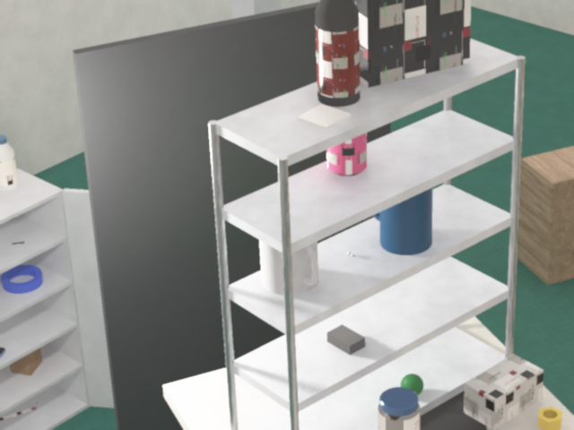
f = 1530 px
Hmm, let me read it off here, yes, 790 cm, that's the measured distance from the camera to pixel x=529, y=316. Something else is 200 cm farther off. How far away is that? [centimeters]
It works out to 990 cm.
